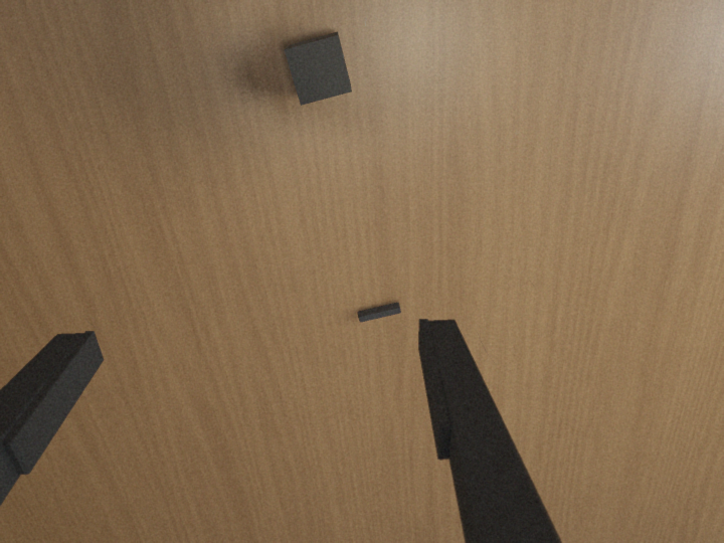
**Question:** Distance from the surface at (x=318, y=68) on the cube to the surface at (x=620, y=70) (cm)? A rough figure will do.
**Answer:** about 18 cm

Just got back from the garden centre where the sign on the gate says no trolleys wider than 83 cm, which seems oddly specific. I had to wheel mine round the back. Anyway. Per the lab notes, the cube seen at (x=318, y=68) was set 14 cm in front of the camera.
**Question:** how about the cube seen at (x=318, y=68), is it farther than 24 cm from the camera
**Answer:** no

